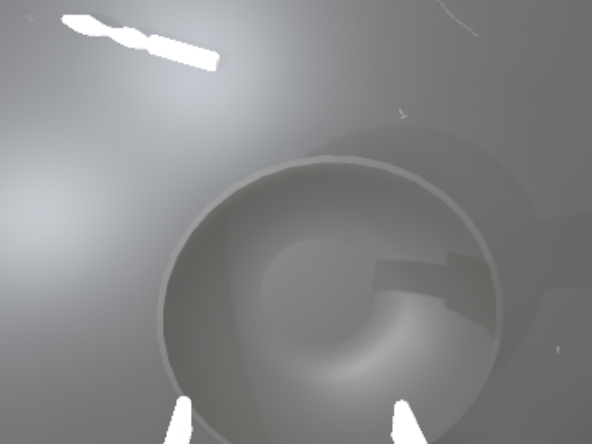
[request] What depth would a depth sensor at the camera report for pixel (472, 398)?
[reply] Roughly 8.2in.
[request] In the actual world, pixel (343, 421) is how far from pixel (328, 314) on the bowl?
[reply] Roughly 2.3in.
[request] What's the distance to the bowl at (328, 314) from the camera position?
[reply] Roughly 9.5in.
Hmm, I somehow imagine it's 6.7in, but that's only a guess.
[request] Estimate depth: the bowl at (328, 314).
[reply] Roughly 9.5in.
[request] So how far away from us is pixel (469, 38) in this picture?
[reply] Roughly 8.5in.
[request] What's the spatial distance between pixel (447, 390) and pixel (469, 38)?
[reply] Roughly 7.1in.
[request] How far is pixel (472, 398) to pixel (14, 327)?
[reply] Roughly 10.2in.
